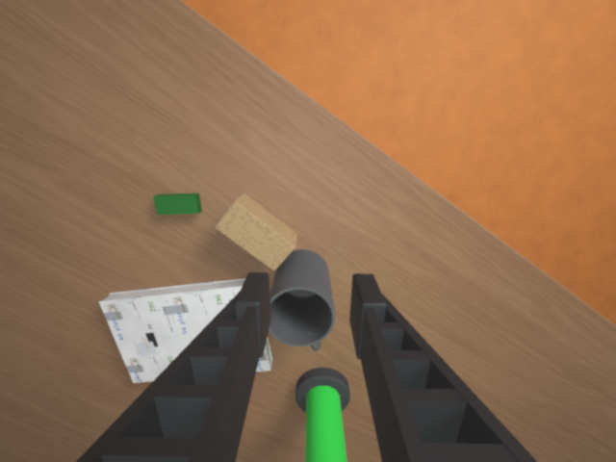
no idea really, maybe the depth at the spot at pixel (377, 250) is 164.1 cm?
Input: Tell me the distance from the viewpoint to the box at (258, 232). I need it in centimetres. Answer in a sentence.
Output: The distance from the camera to the box at (258, 232) is 32.9 cm.
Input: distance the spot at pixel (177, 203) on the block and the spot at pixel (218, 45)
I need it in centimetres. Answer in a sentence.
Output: The Euclidean distance from the spot at pixel (177, 203) on the block to the spot at pixel (218, 45) measures 19 cm.
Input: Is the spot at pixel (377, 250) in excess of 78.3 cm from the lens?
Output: No
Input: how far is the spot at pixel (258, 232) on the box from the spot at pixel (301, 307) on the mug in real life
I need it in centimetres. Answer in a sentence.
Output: The 3D distance between the spot at pixel (301, 307) on the mug and the spot at pixel (258, 232) on the box comes to 12.7 cm.
